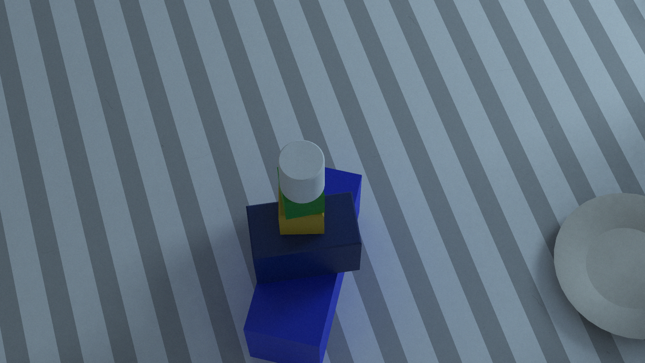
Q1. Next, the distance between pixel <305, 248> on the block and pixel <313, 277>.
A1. 6 cm

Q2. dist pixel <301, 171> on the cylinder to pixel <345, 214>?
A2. 11 cm

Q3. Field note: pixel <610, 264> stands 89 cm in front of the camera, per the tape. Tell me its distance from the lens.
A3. 89 cm

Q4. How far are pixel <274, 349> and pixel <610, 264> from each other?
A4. 32 cm

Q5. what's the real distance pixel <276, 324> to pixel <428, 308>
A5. 16 cm

